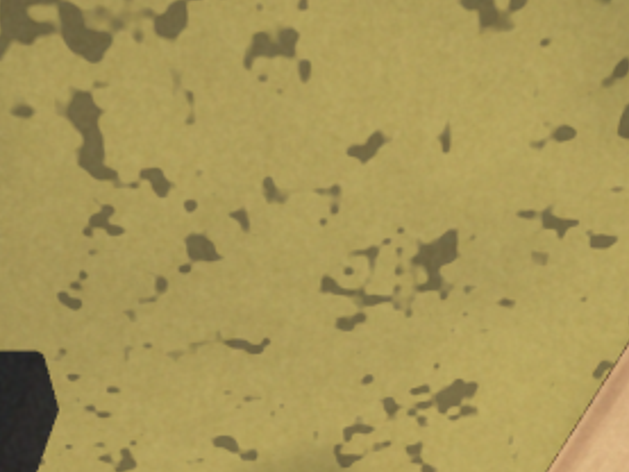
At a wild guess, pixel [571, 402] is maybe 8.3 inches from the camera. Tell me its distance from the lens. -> Roughly 7 inches
